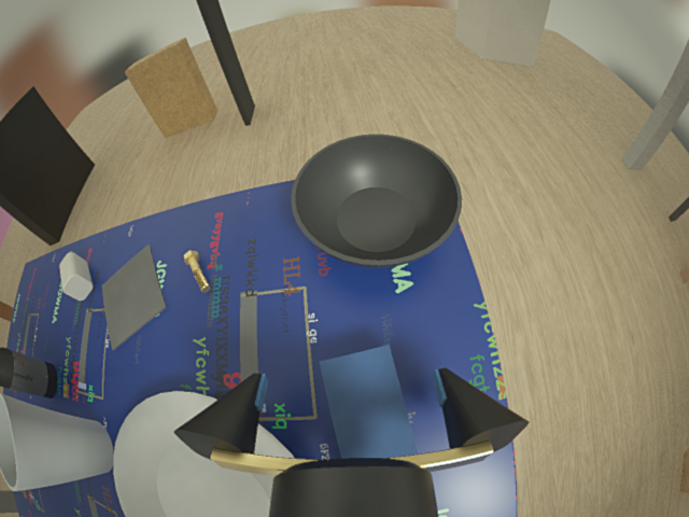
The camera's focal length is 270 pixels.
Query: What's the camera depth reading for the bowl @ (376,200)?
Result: Around 219 mm.
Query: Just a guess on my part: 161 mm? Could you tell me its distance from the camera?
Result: That's 219 mm.
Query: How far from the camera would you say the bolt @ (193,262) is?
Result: About 202 mm.
